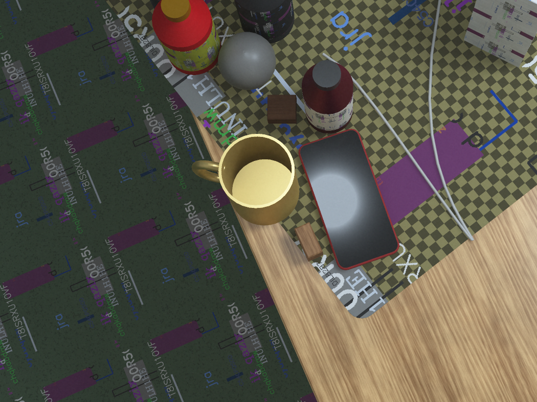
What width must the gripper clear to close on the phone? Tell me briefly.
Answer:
Looks like 0.074 meters.
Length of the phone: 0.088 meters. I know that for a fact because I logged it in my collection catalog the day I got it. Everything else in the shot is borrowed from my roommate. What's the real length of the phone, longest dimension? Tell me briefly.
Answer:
It's 0.088 meters long.
